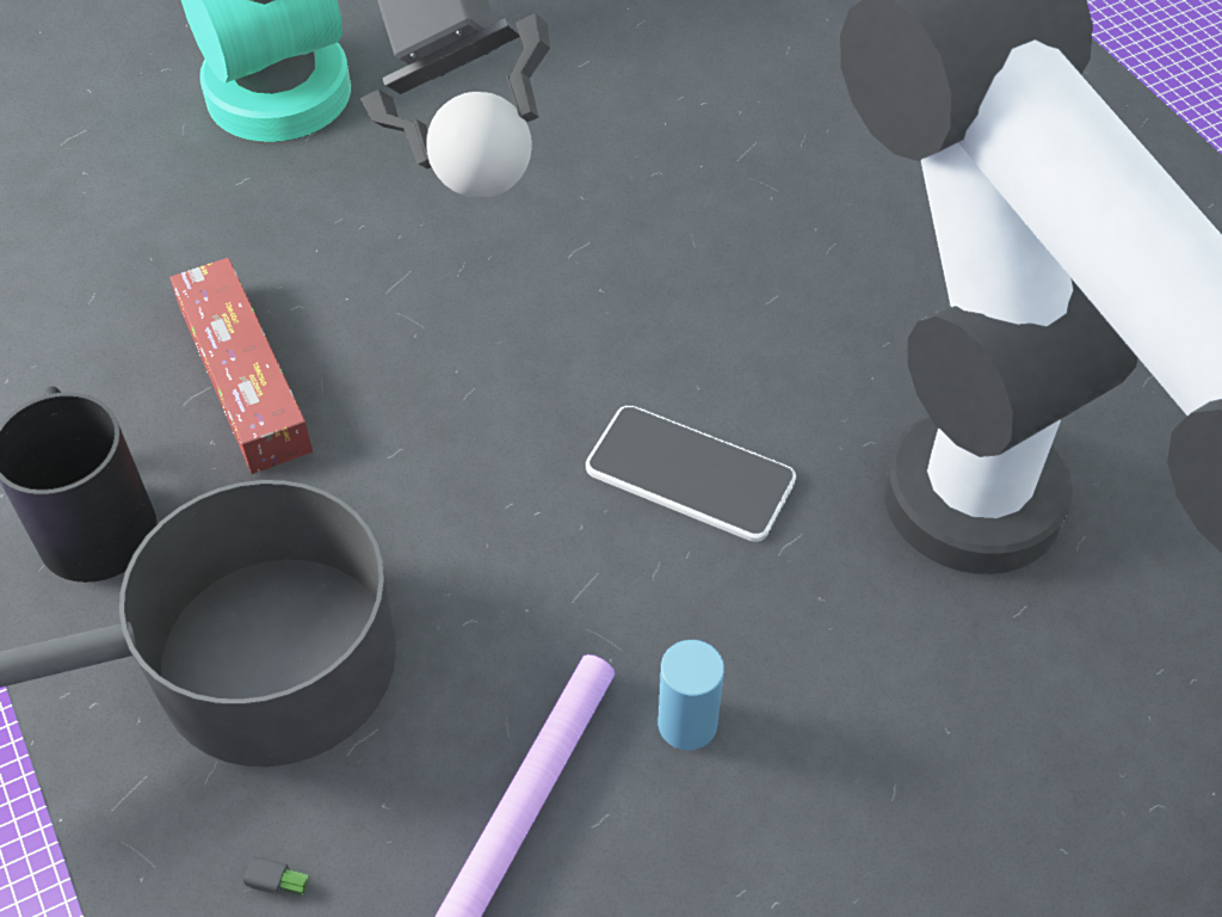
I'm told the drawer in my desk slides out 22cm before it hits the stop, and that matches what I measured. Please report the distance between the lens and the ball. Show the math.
True size ≈ 6.5 cm
Edge pixels: (442, 107), (516, 182)
Size in the image = √((516 − 442)² + (182 − 107)²) = 105 px
Focal length ≈ 1560 px
Distance = focal length × true size ÷ size in the image = 1560 × 6.5 ÷ 105 = 96.6 cm
